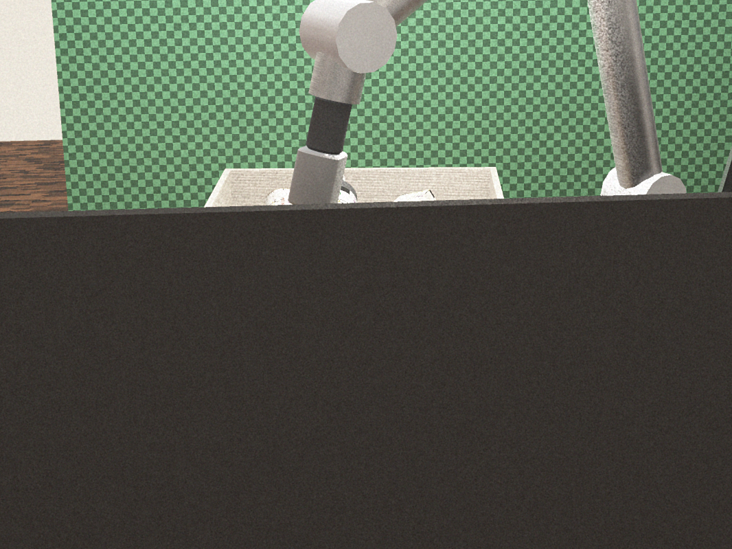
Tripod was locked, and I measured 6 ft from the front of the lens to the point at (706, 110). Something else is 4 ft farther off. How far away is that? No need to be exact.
That comes to 10 ft.
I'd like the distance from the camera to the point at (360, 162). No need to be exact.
It's 6 ft away.
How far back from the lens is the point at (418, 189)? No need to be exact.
5 ft.
